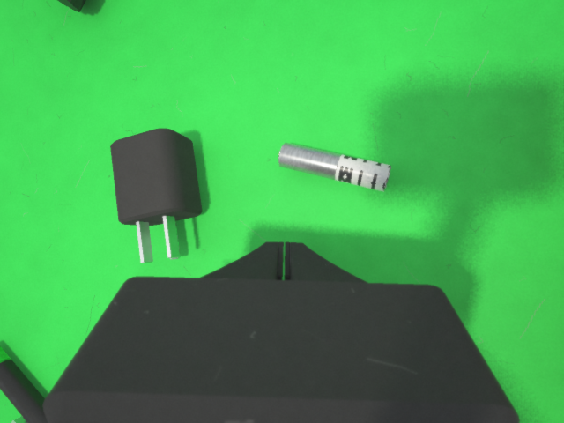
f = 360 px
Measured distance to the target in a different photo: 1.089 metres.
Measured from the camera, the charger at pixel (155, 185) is 0.142 metres away.
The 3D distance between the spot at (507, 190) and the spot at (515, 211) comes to 0.008 metres.
